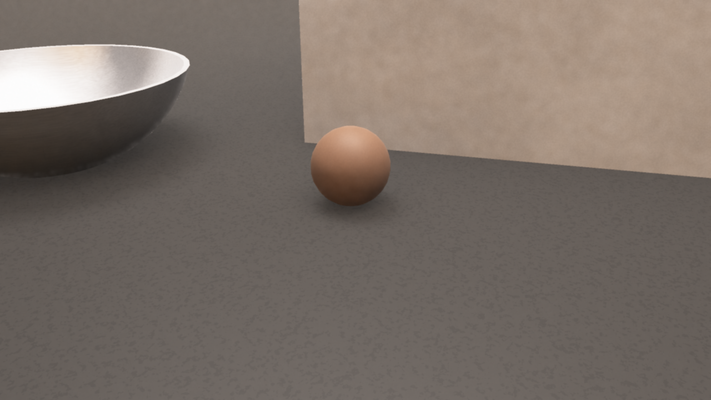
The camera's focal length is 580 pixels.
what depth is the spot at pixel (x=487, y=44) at Approx. 300 millimetres.
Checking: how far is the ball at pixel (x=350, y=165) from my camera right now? Approx. 247 millimetres.
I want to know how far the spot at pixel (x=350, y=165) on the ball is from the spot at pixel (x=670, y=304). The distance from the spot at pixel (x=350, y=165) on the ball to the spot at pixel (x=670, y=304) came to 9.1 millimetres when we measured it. About 131 millimetres, going by the photo. Is 9.1 millimetres a typo?
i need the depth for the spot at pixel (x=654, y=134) Approx. 297 millimetres.
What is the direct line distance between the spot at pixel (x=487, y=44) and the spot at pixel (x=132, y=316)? Approx. 214 millimetres.
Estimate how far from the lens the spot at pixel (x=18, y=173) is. Approx. 283 millimetres.
